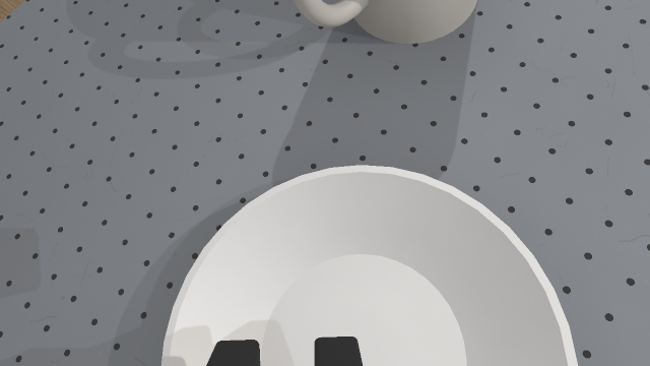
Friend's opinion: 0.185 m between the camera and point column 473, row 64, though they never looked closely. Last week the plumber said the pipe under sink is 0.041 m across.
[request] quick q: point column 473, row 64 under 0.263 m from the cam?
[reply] yes
